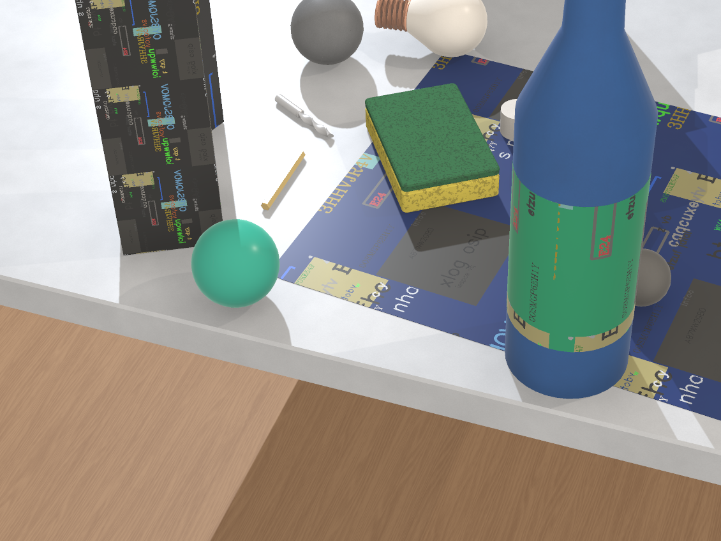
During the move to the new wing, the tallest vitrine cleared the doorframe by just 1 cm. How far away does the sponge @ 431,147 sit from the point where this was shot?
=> 104 cm
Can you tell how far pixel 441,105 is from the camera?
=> 107 cm
